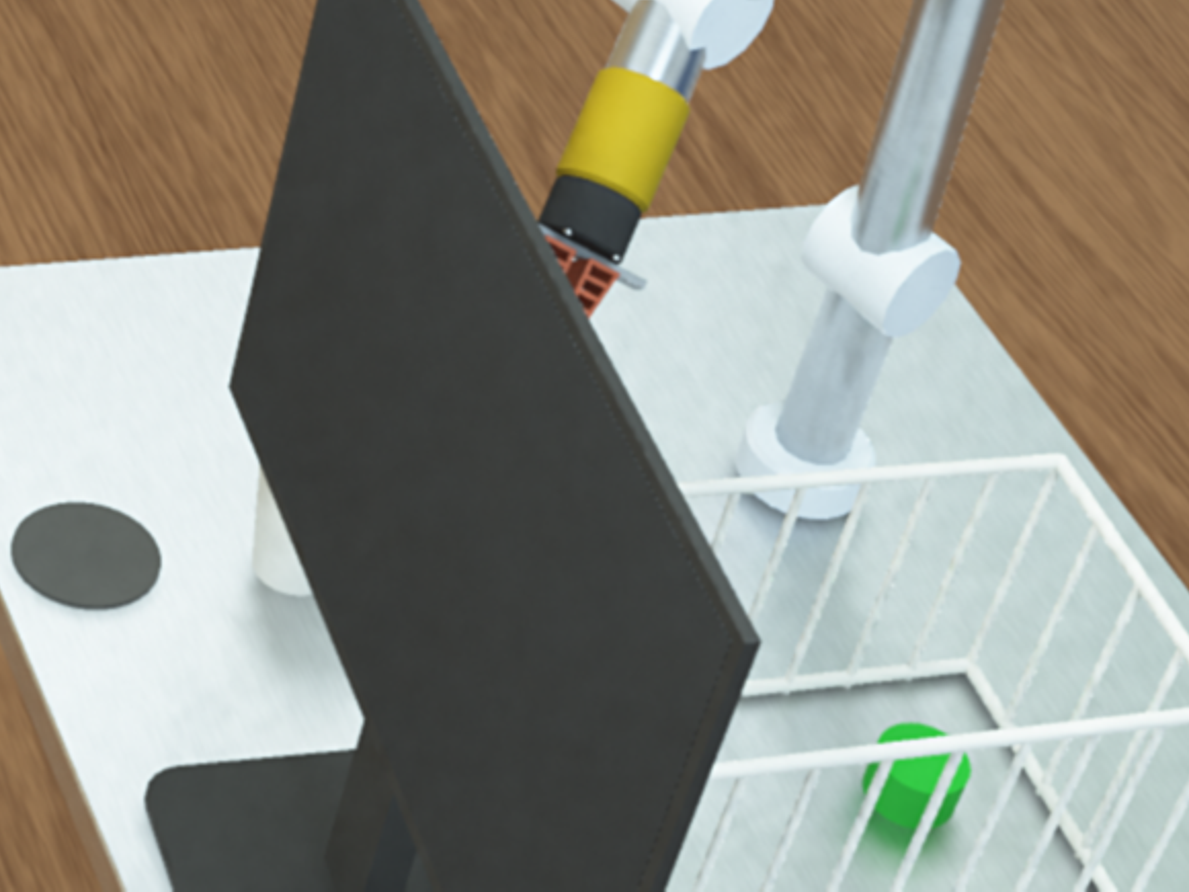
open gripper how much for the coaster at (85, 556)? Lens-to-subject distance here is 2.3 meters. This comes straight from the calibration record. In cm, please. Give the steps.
Depth ≈ 230.0 cm, as given
Endpoints: (11, 556), (160, 556)
Apparent span = 160 - 11 = 149 px
Focal length ≈ 3260 px
True span = depth × apparent span / focal length = 230.0 × 149 / 3260 = 10.5 cm
